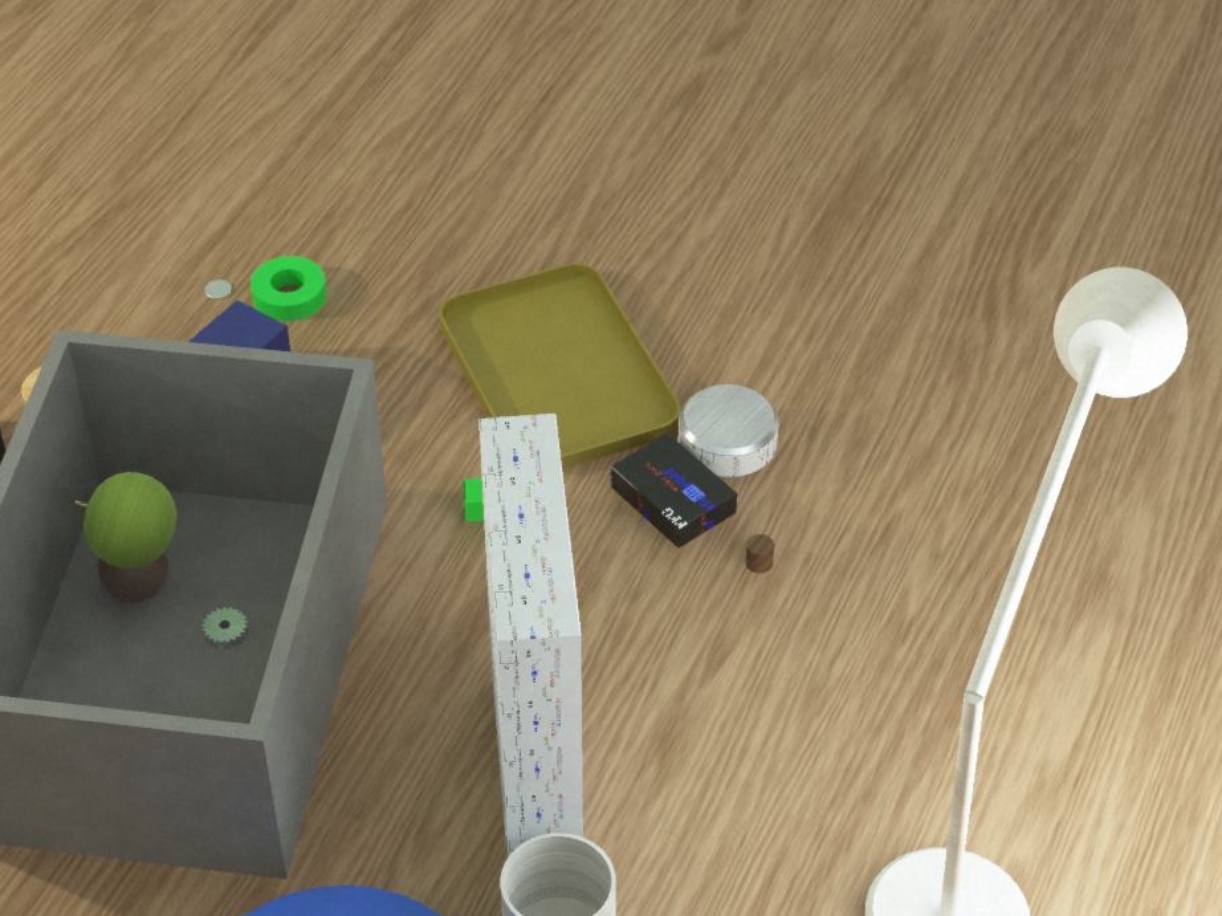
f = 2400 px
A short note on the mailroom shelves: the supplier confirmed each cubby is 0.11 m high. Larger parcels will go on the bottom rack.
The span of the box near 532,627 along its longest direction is 0.3 m.
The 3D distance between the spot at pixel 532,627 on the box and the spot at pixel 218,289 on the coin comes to 0.78 m.
